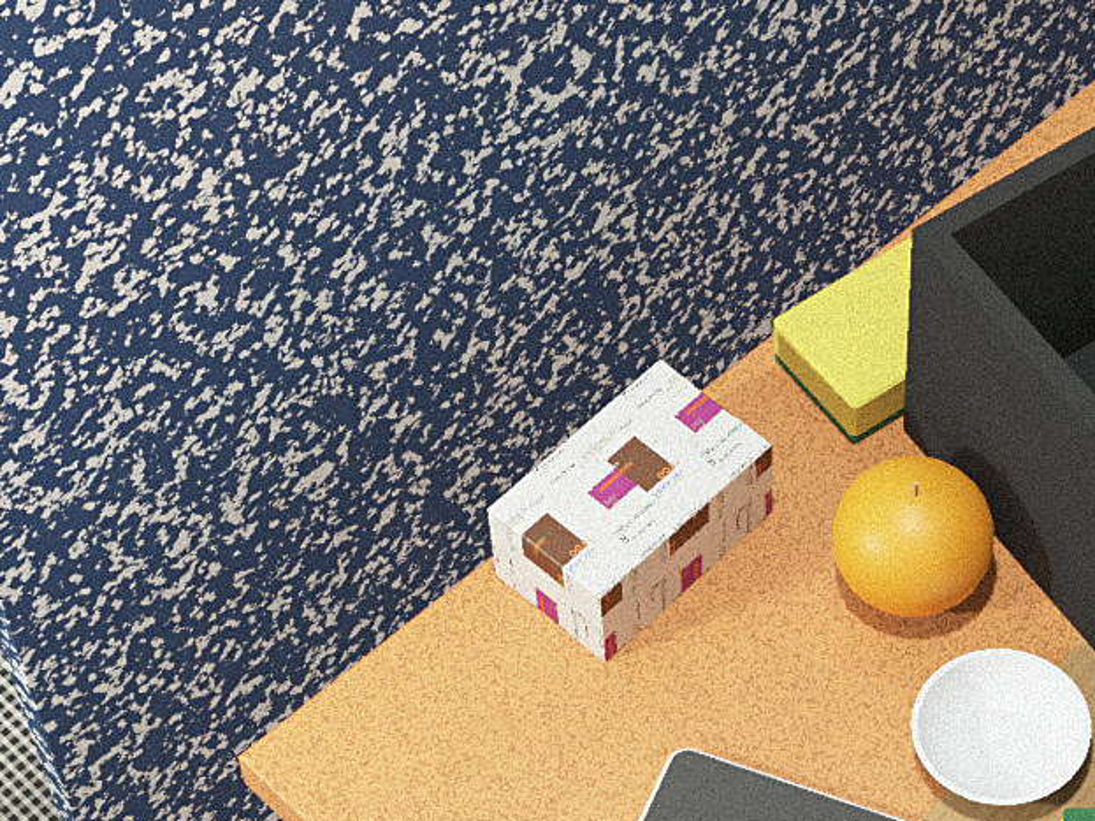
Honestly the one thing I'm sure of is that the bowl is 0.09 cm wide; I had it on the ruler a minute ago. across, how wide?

It looks closer to 0.09 meters, so I'd double-check that 0.09 cm.

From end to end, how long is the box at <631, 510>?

It measures roughly 0.14 meters.

